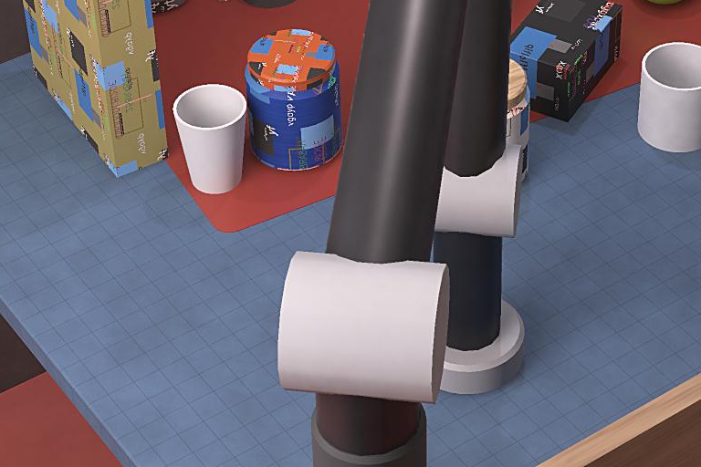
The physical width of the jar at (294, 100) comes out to 0.09 m.
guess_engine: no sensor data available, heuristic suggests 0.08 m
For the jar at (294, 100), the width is 0.09 m.
